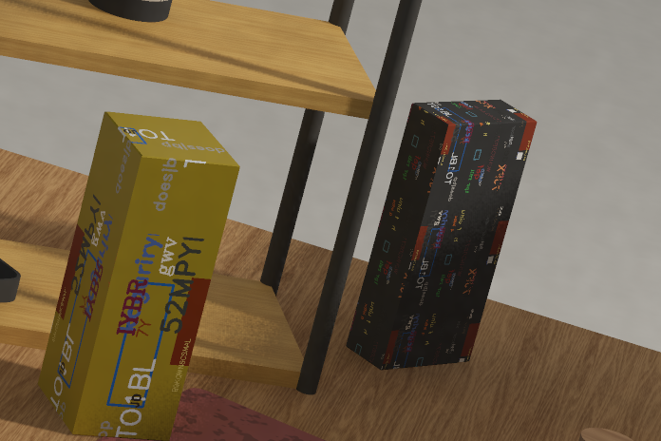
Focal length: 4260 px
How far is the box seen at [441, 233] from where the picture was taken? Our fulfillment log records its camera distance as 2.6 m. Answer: 2.6 m
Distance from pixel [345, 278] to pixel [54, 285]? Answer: 0.18 m
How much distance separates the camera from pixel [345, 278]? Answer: 2.53 m
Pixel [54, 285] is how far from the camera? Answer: 2.58 m
